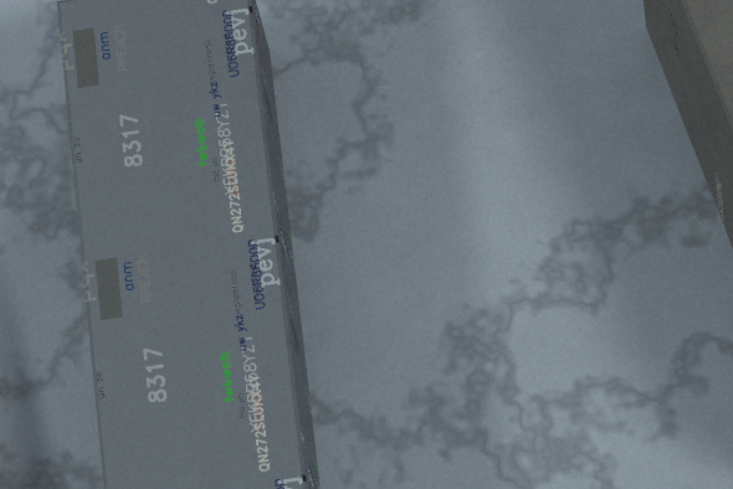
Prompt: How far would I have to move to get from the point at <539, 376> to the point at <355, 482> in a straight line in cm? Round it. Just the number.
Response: 5

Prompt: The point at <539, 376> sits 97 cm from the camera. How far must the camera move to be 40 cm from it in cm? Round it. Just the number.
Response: 57

